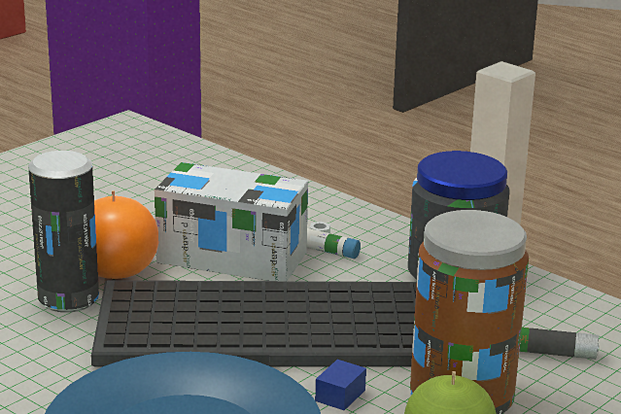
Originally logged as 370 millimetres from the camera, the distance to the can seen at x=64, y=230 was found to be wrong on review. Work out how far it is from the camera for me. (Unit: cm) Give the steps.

Real span ≈ 14.0 cm
Edges: (59, 150), (70, 311)
Apparent span = sqrt((70 - 59)^2 + (311 - 150)^2) = 161 px
Focal length ≈ 1470 px
Depth = focal length * real span / apparent span = 1470 * 14.0 / 161 = 127.8 cm
